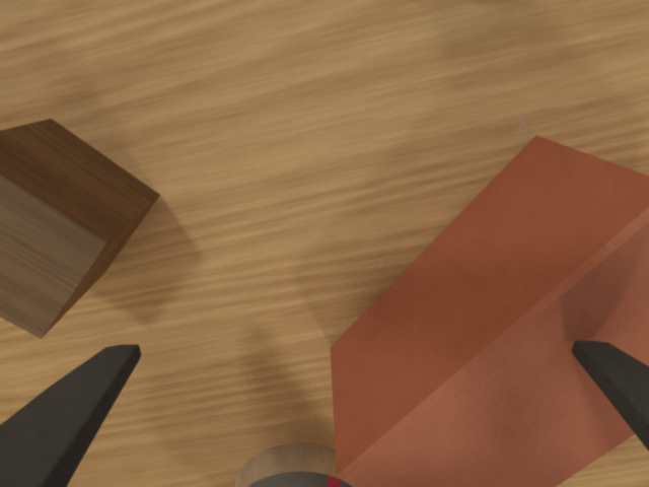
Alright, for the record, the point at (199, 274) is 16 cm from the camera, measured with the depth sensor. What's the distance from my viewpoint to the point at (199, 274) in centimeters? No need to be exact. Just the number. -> 16
